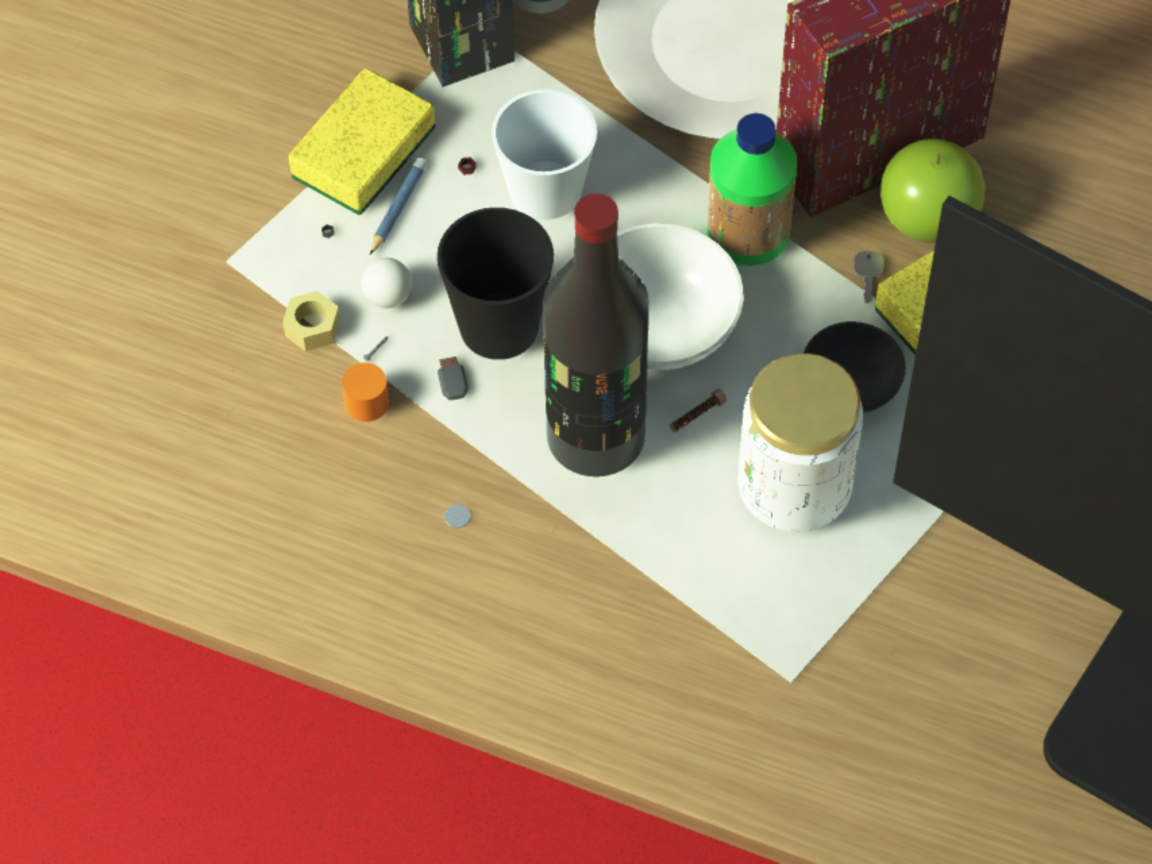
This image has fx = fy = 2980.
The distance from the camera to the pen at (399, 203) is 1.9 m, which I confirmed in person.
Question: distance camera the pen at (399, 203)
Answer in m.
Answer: 1.9 m.

